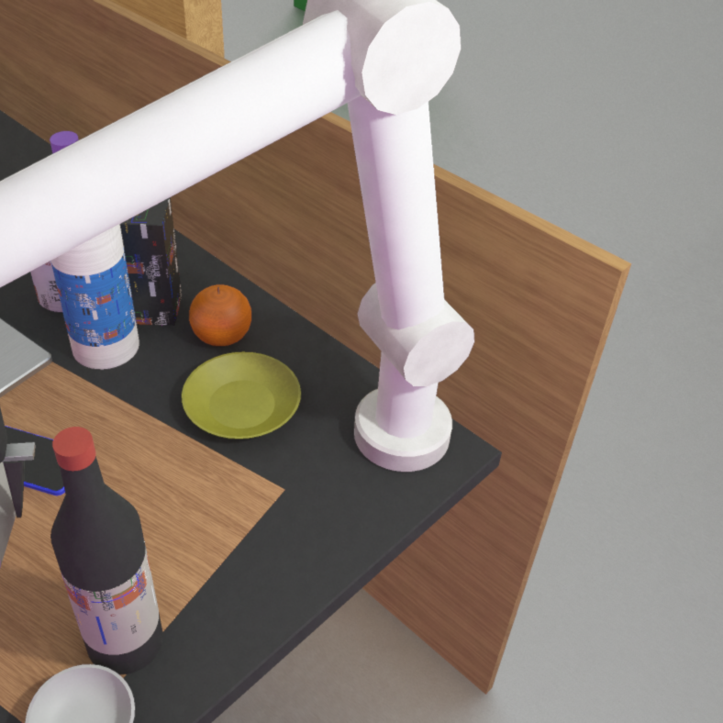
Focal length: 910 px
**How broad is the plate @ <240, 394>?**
My estimate is 5.7 inches.

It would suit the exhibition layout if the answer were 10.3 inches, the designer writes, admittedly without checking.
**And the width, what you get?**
Somewhere near 5.7 inches.

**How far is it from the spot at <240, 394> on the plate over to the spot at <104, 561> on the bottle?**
About 16.5 inches apart.

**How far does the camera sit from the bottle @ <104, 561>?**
I'd estimate 29.3 inches.

